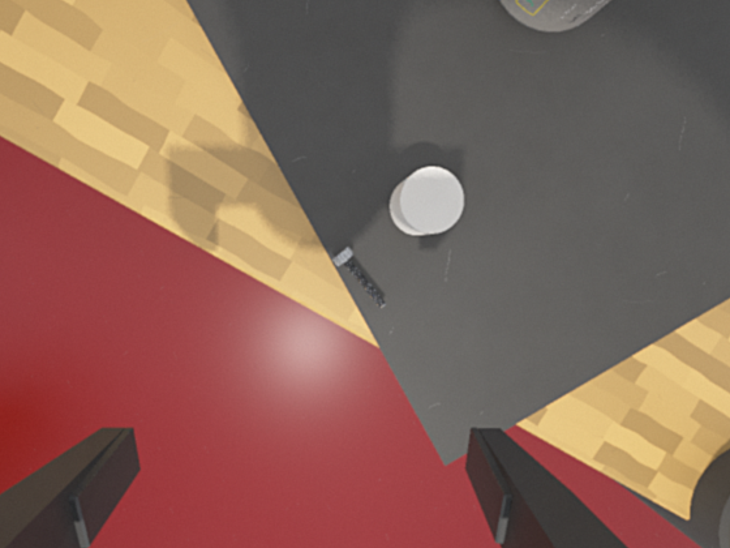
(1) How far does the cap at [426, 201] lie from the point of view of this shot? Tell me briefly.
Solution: It's about 19.5 cm away.
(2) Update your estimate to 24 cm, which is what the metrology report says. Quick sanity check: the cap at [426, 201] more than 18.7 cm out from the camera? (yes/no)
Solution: Yes.
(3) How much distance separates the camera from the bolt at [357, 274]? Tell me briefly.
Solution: That's 26.2 cm.
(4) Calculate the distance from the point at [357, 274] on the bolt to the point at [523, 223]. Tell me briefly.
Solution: I get 13 cm.
